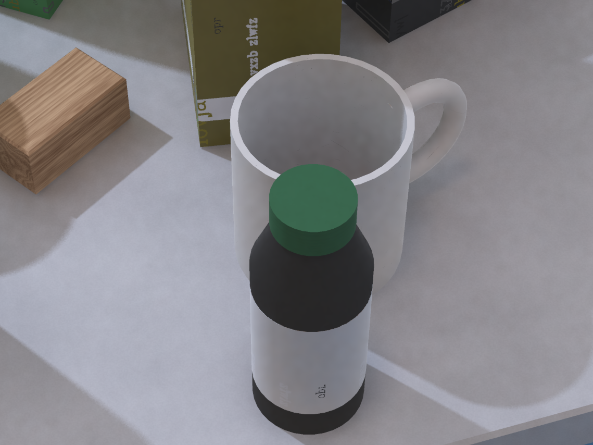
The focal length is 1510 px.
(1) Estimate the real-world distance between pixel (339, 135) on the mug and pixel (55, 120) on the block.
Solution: About 123 millimetres.
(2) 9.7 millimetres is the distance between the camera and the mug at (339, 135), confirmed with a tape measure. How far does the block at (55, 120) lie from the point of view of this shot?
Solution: About 650 millimetres.
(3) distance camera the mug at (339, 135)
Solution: 9.7 millimetres can't be right. It looks like about 639 millimetres.
